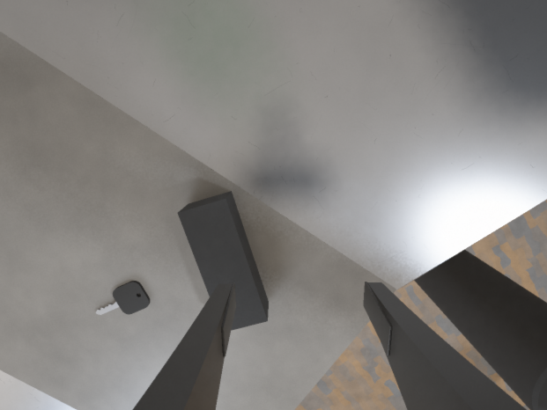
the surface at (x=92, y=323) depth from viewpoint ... 0.283 metres
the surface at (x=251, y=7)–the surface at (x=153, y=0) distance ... 0.068 metres
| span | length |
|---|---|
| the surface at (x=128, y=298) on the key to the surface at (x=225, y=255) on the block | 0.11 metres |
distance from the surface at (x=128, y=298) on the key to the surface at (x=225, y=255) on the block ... 0.11 metres
